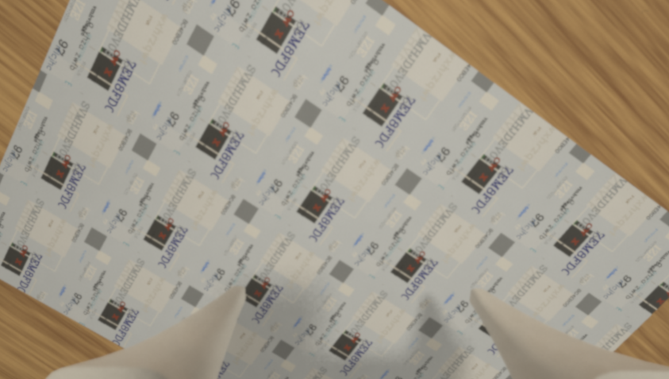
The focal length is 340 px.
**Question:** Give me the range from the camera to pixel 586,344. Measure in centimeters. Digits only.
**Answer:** 8.4

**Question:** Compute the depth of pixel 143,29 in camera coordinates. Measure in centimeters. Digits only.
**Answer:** 14.3

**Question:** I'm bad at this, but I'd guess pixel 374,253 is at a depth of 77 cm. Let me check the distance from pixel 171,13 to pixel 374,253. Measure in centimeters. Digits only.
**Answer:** 13.6

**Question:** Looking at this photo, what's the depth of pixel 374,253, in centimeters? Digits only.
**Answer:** 16.3

